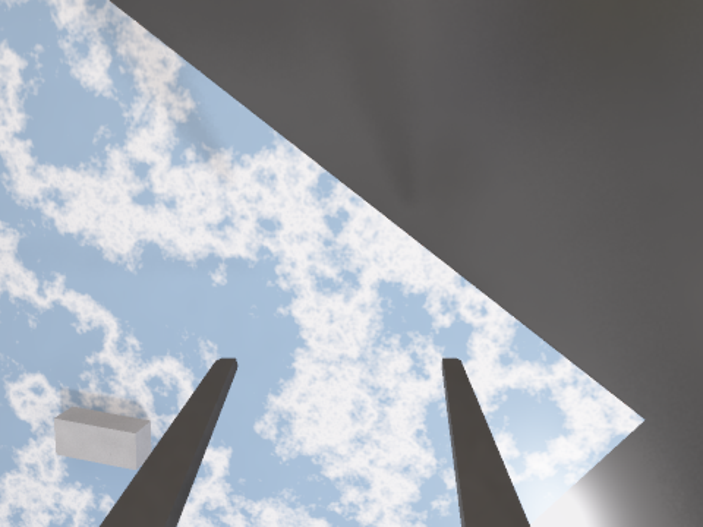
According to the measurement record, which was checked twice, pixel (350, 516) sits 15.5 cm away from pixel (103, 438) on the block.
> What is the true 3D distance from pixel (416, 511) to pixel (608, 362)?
14.1 cm.
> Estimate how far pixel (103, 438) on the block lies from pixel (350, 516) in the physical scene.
15.5 cm.
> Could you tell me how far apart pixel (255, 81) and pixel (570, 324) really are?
20.3 cm.
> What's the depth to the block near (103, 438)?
27.1 cm.
